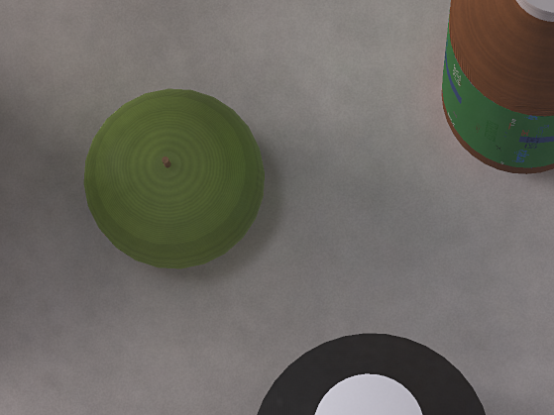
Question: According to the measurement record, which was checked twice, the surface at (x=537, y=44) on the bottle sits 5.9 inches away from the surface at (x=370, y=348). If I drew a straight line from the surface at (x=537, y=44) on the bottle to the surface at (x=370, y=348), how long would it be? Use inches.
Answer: 5.9 inches

